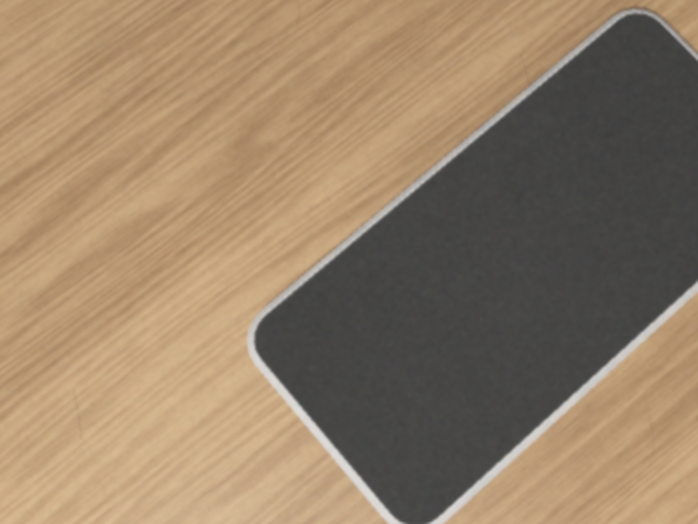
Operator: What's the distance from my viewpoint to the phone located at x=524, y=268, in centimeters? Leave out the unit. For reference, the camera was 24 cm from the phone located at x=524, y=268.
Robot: 24
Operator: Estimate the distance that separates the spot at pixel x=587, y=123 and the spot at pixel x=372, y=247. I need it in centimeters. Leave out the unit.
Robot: 5
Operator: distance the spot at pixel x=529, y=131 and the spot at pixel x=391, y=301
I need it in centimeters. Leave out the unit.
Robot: 5
